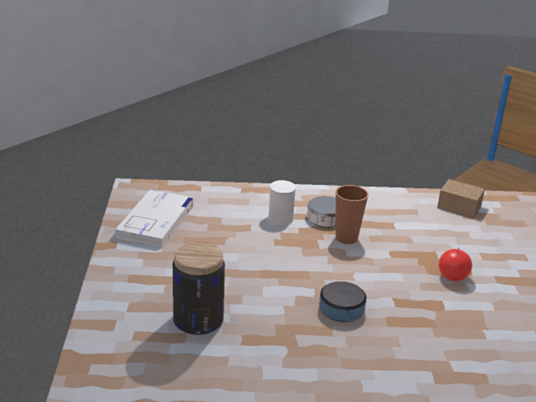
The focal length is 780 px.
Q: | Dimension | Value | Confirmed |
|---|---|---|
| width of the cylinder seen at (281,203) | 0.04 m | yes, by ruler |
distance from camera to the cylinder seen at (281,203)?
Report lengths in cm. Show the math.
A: Actual size ~ 4.0 cm (as stated)
Endpoints: (269, 202), (294, 203)
Apparent size = sqrt((294 - 269)**2 + (203 - 202)**2) = 25 px
Depth = focal length * actual size / apparent size = 780 * 4.0 / 25 = 124.8 cm
